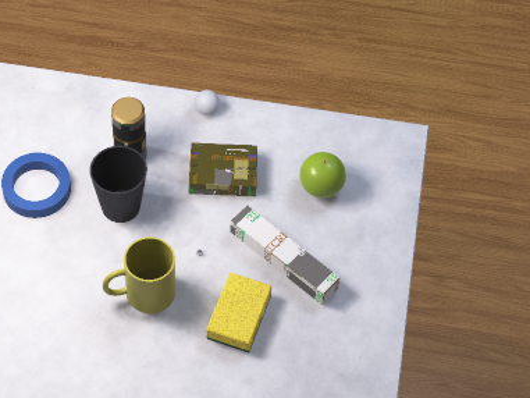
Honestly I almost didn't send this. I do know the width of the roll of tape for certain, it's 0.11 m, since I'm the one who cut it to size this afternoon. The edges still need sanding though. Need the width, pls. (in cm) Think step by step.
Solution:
Actual size ~ 11.0 cm (given)
There's nothing to calculate: the width is 11.0 cm.
